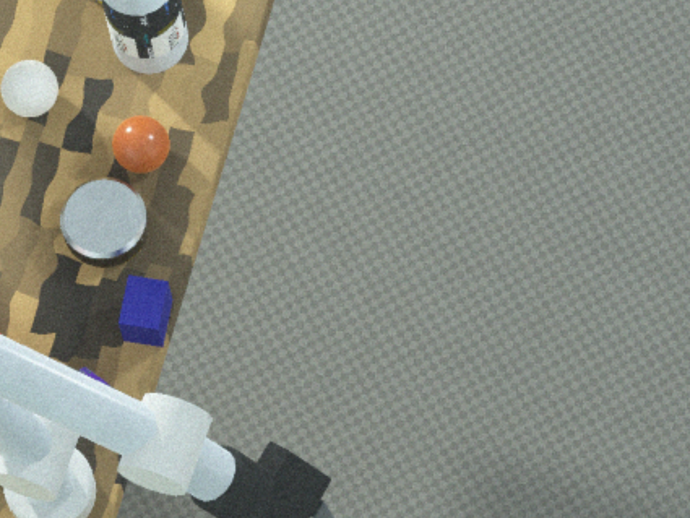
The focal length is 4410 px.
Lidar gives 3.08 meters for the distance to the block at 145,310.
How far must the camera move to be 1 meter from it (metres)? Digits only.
2.08
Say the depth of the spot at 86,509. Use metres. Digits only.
3.06
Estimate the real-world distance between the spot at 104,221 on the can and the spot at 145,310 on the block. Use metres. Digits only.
0.08
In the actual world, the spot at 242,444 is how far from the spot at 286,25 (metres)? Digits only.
0.39
